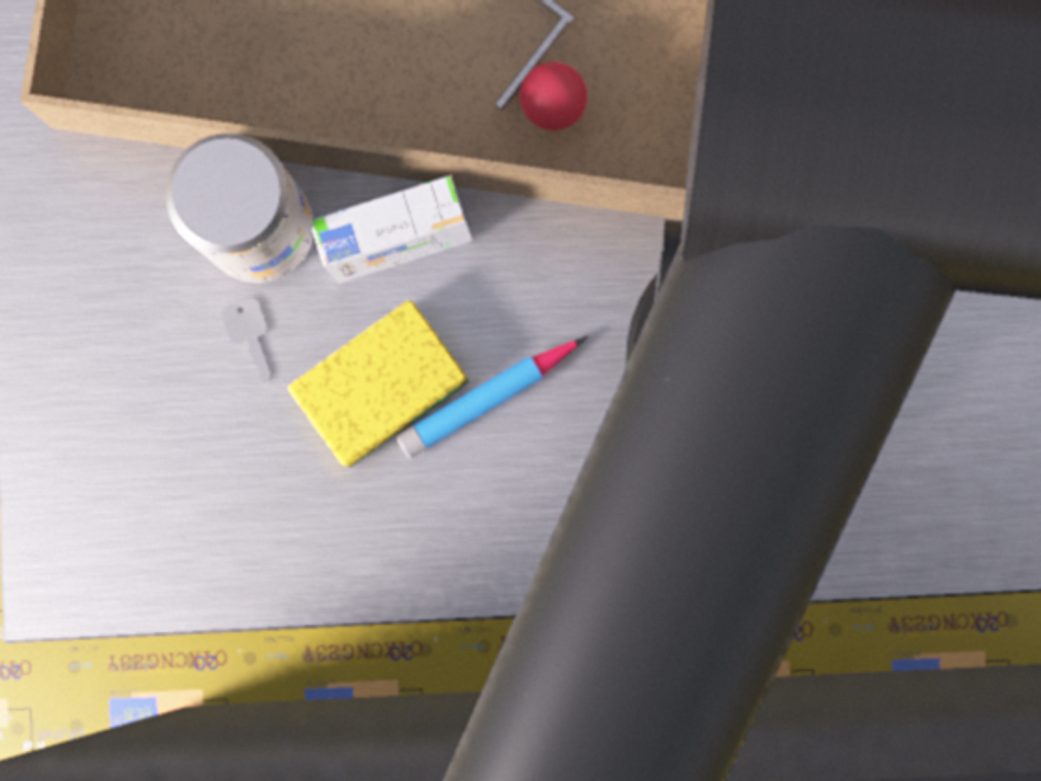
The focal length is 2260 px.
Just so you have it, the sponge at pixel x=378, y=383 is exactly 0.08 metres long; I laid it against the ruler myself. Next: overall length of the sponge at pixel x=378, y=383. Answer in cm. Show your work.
Physical size = 8.0 cm, as given
There's nothing to calculate: the length is 8.0 cm.
